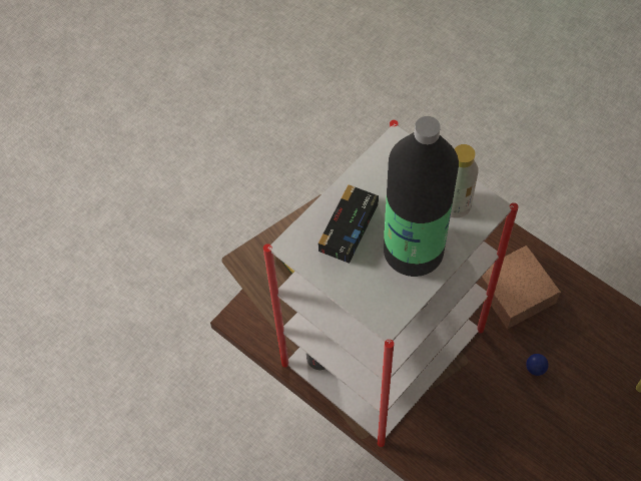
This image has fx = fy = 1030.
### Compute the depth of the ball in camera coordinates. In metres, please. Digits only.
1.85

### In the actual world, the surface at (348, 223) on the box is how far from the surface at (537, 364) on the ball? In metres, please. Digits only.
0.56

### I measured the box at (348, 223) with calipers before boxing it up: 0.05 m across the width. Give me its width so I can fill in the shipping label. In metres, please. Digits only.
0.05

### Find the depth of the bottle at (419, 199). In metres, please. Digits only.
1.25

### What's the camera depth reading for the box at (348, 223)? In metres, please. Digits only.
1.45

